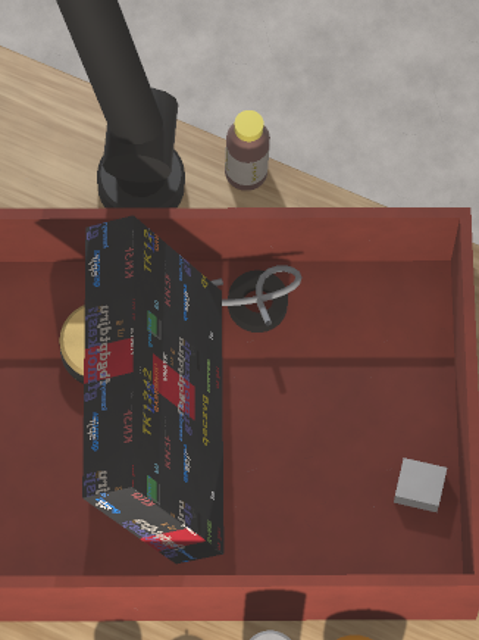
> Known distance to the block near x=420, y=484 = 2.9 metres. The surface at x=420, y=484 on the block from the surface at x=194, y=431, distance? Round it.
0.2 metres
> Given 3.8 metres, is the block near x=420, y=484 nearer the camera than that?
Yes
